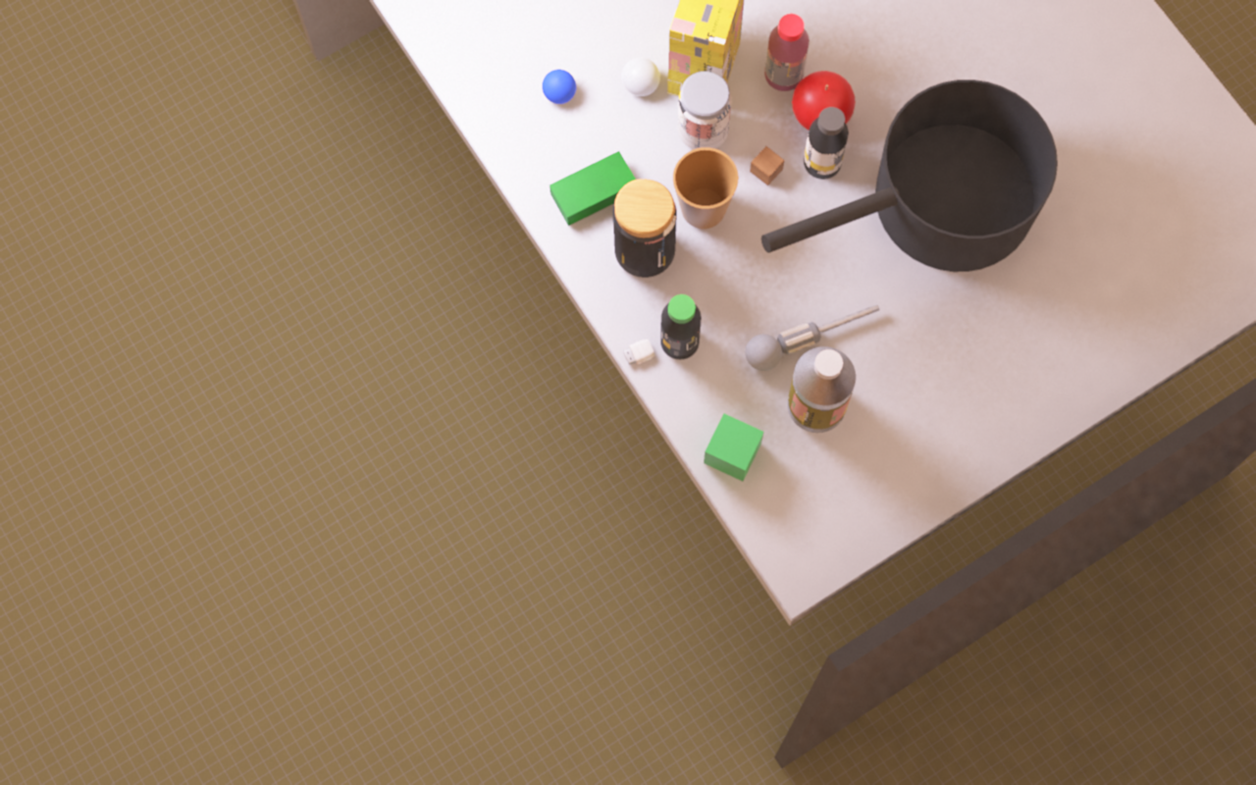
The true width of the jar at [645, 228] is 0.07 metres.
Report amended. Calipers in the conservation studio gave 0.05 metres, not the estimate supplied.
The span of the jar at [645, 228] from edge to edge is 0.05 metres.
